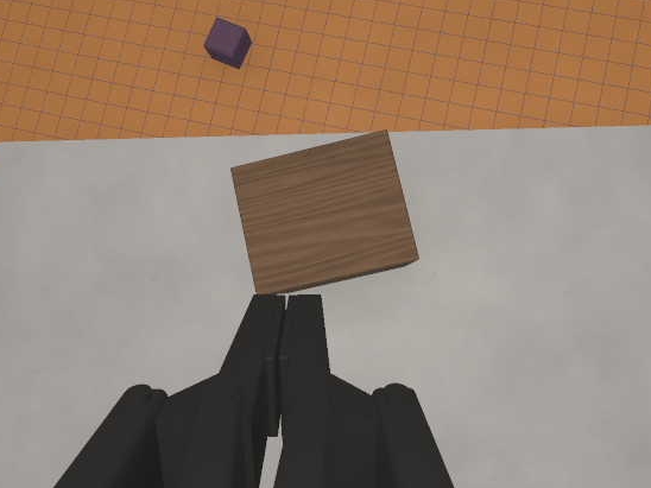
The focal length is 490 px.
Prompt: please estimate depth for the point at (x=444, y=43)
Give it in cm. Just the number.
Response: 31.9

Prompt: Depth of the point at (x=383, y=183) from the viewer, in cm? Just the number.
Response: 22.2

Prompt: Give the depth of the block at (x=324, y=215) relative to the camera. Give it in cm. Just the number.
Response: 22.3

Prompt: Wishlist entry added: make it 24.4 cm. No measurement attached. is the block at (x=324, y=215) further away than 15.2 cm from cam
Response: Yep.

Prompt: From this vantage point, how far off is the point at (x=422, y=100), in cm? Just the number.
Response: 31.7

